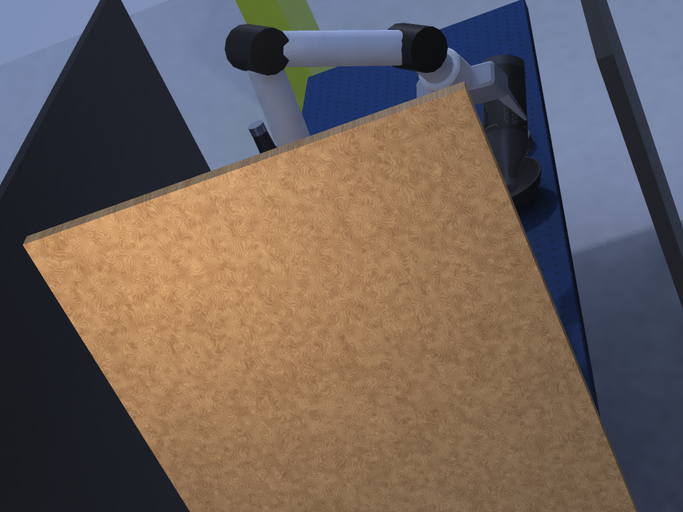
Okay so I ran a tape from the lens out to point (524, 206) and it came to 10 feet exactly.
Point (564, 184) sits 16 feet from the camera.
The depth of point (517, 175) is 10 feet.
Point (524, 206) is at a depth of 10 feet.
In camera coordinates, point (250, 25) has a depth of 8 feet.
